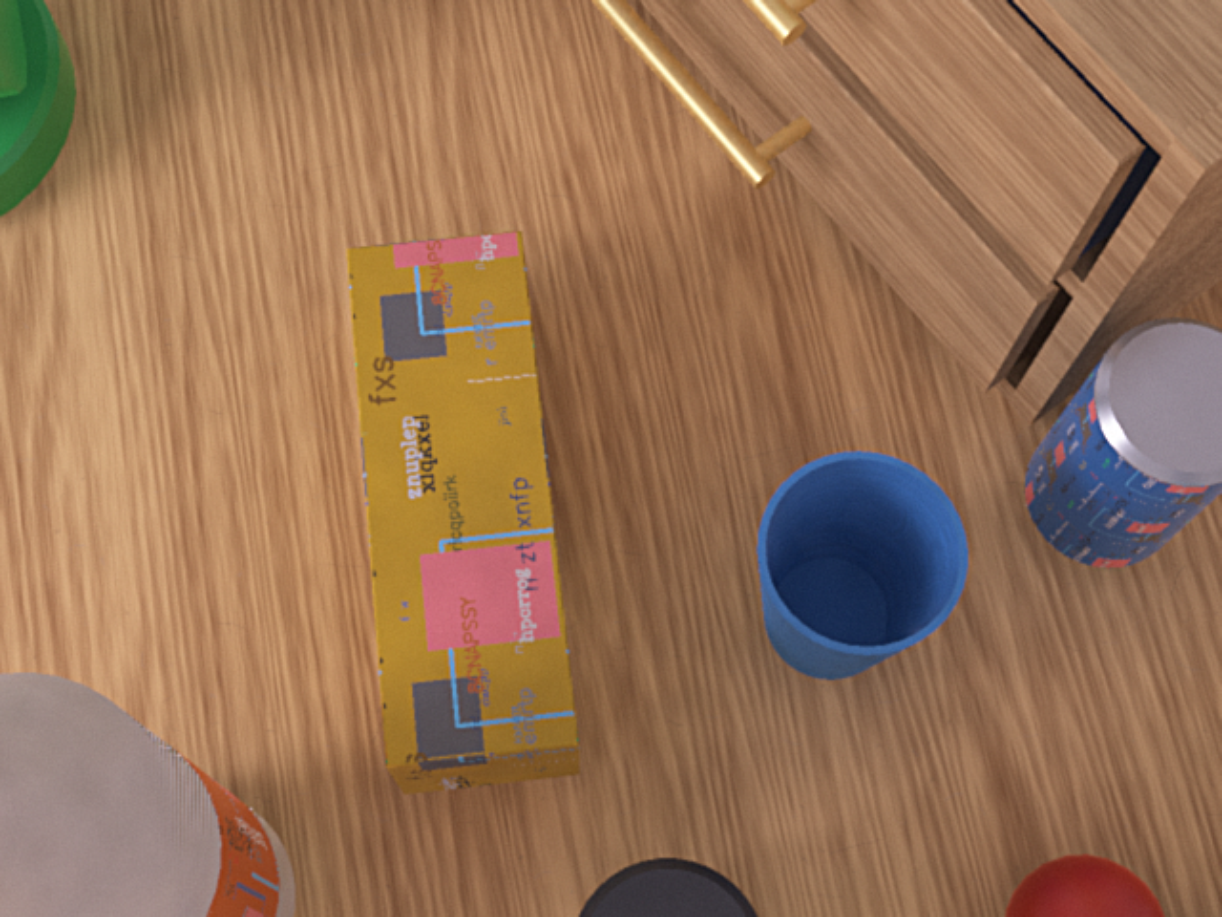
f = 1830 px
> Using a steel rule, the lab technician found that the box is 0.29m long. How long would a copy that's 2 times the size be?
It works out to 0.58m.
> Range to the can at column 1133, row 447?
It's 0.885m away.
